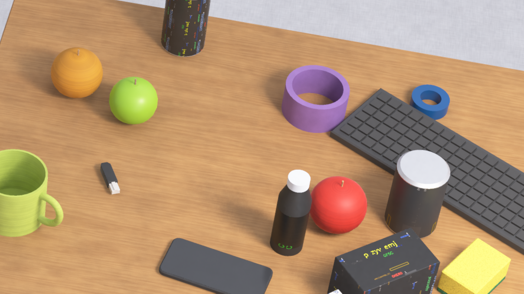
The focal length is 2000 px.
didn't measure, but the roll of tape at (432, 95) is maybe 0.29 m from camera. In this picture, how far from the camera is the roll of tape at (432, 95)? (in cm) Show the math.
Actual span ≈ 5.9 cm
Opposite edges: (414, 90), (447, 109)
Apparent span = √((447 - 414)² + (109 - 90)²) = 38 px
Depth = focal length · actual span / apparent span = 2000 · 5.9 / 38 = 310.5 cm
